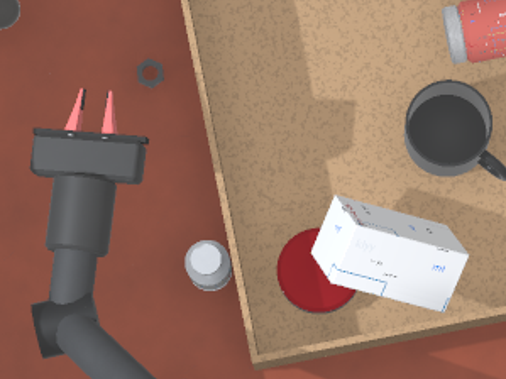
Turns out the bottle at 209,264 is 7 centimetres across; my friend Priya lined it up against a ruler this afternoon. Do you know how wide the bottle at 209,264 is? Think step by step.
Real size = 7.0 cm (from the question)
Answer: 7.0 cm
